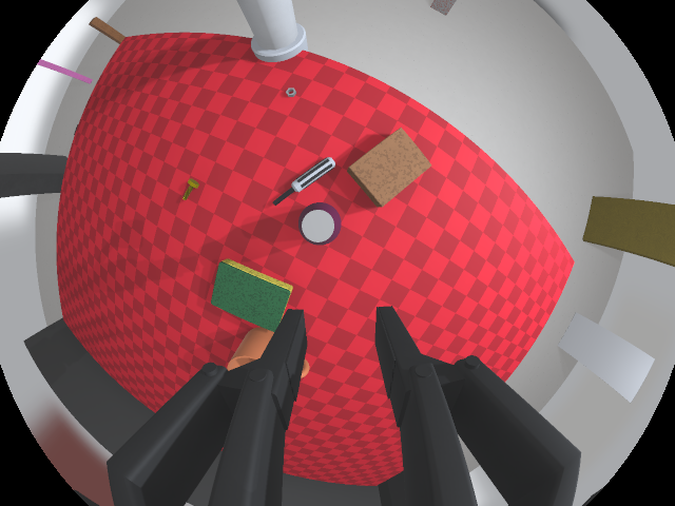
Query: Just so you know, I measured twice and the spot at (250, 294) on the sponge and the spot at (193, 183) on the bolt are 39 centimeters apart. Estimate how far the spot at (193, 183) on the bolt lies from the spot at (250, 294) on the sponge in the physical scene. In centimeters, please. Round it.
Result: I get 39 centimeters.
